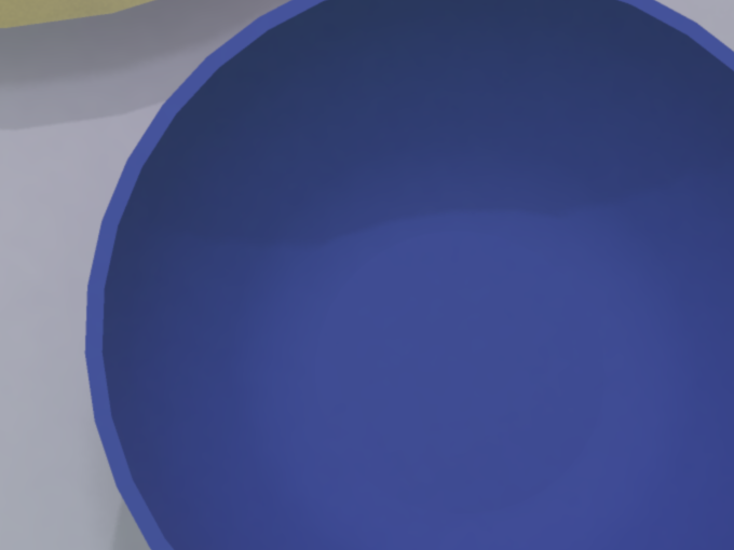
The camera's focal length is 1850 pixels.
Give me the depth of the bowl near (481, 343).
roughly 36 cm
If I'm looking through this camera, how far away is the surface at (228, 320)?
roughly 35 cm
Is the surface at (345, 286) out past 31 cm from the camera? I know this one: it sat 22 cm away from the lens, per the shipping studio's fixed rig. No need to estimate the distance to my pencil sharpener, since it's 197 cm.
nope
